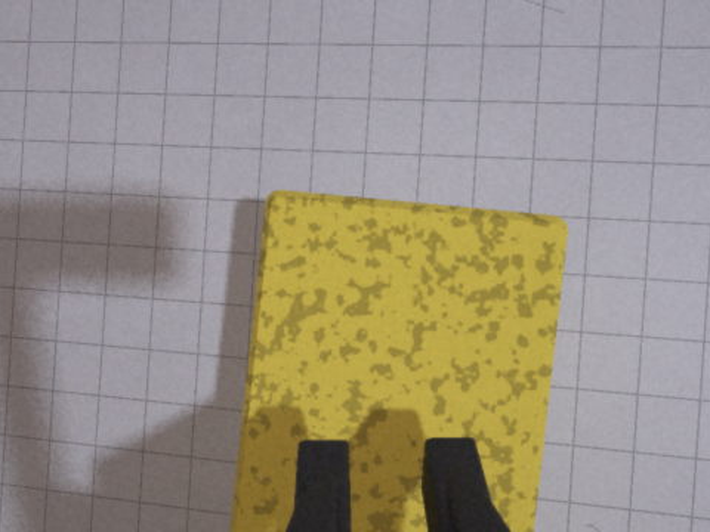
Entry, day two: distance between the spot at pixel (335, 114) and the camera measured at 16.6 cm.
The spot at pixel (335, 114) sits 16.6 cm from the camera.
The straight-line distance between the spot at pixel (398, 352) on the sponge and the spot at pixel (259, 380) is 3.2 cm.
